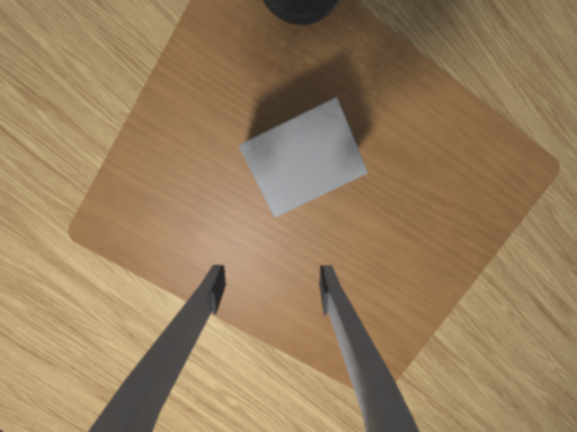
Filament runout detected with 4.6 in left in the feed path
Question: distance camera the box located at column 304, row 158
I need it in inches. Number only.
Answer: 10.9

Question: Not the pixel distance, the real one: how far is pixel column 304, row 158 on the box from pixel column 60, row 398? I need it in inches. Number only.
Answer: 17

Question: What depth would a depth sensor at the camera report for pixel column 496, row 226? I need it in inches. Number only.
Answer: 15.6

